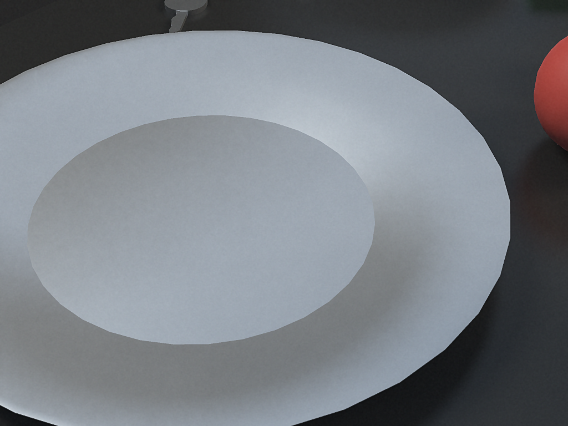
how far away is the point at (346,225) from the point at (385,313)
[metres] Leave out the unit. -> 0.059
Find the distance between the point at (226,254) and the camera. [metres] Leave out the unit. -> 0.393
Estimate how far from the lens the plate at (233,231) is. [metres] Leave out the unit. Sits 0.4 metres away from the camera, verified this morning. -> 0.4
